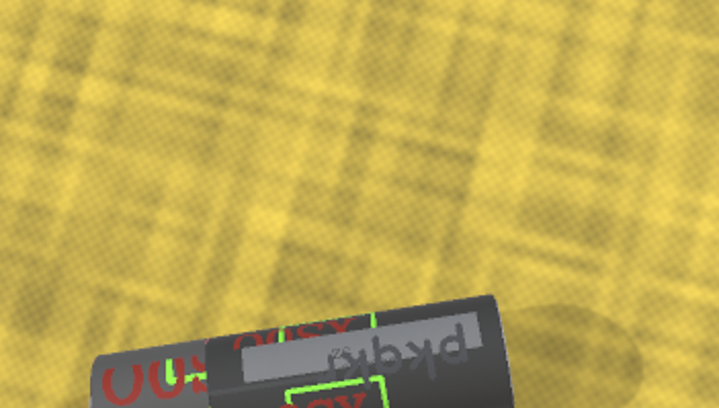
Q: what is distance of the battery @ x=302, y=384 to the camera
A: About 177 millimeters
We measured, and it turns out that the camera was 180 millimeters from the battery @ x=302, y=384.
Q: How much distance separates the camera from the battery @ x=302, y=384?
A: 180 millimeters
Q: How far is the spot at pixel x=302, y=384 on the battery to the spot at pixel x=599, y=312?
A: About 41 millimeters
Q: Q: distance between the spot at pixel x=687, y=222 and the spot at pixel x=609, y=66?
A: About 23 millimeters
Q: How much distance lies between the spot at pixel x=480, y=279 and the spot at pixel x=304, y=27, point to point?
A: About 42 millimeters
